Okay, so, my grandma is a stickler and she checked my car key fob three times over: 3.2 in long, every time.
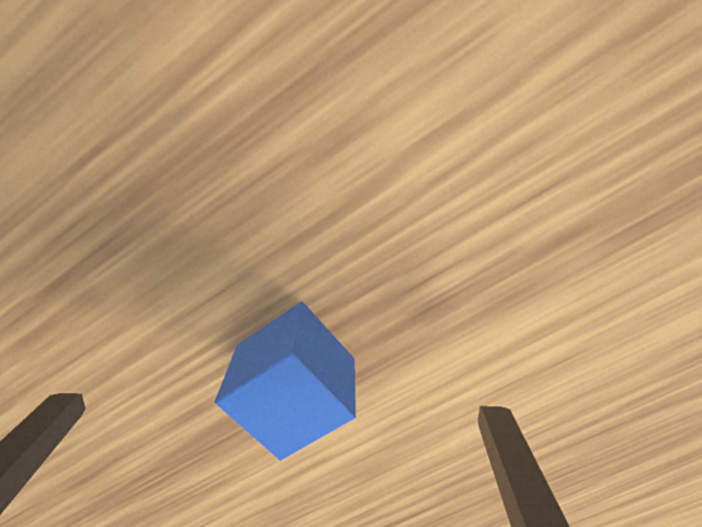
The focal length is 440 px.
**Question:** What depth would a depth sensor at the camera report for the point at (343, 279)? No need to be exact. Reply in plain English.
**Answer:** The point at (343, 279) has a depth from the camera of 6 in.

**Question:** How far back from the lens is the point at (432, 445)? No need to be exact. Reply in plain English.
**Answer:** Along the camera's viewing axis, the point at (432, 445) is 7 in out.

